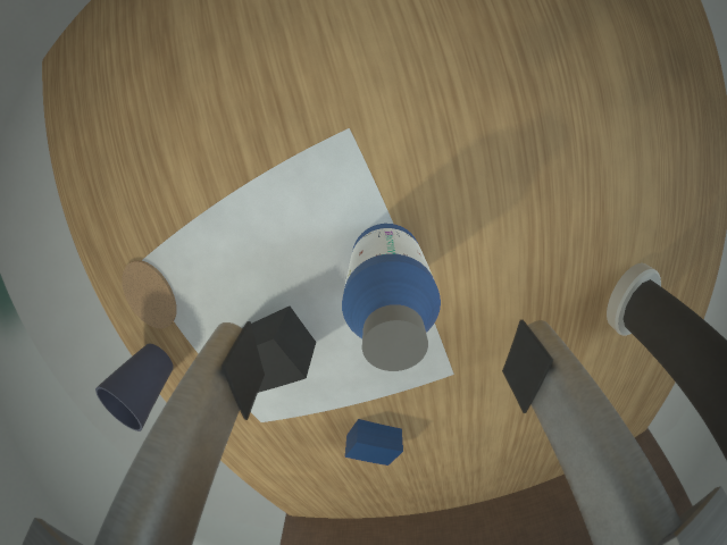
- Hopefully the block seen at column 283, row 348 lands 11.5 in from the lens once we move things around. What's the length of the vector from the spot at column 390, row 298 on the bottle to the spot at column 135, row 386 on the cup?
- Approx. 11.8 in
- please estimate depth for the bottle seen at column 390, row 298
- Approx. 5.2 in
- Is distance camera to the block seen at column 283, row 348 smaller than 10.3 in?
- Yes
